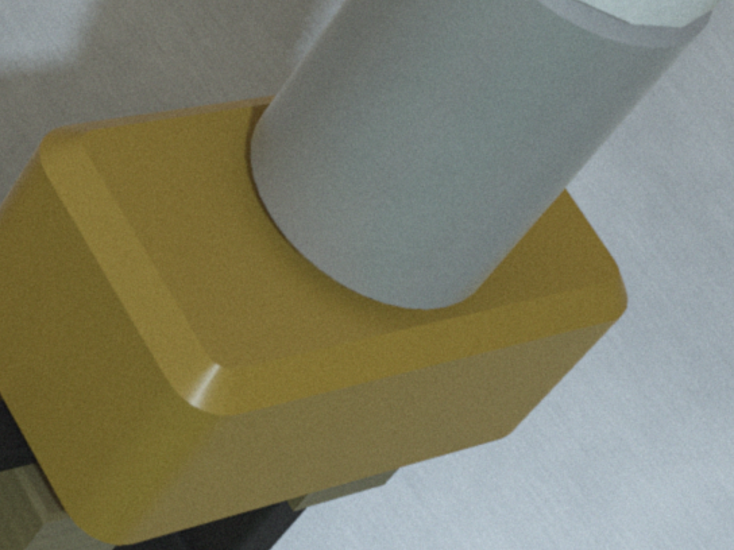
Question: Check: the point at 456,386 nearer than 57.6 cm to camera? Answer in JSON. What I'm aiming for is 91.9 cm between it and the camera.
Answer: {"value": true}

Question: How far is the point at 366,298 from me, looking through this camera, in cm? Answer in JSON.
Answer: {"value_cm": 39}

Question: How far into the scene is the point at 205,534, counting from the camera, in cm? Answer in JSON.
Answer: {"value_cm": 48}

